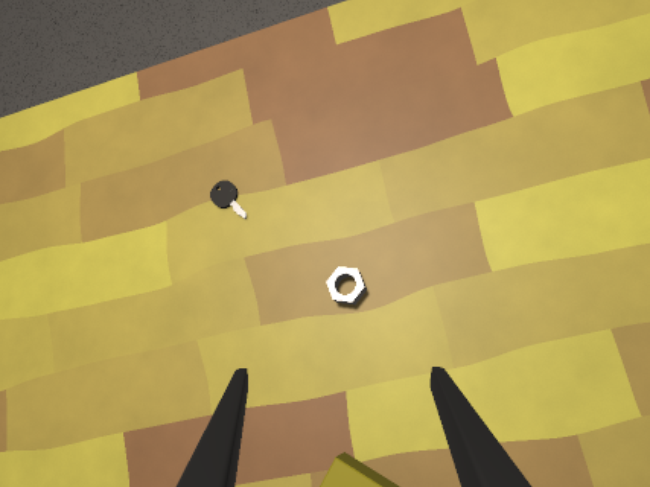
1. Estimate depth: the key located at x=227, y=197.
Maybe 17.9 inches.
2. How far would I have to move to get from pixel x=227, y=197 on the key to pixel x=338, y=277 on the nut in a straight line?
Roughly 4.8 inches.
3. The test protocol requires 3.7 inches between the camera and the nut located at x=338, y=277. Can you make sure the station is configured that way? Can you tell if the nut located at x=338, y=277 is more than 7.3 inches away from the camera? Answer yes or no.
yes
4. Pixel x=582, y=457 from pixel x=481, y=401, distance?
About 2.8 inches.
